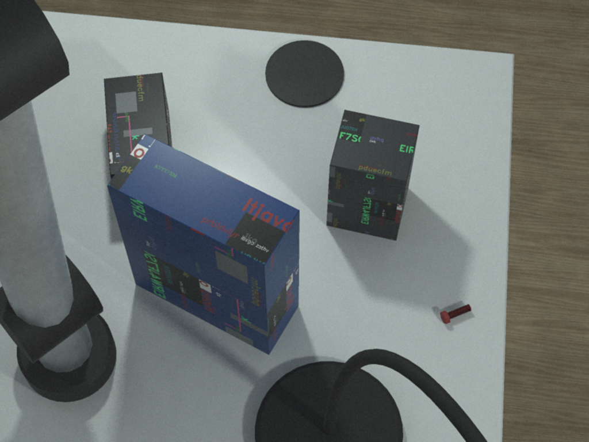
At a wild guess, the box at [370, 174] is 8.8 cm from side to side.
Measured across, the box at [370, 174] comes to 7.9 cm.
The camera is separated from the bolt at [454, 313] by 120.8 cm.
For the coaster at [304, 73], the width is 9 cm.
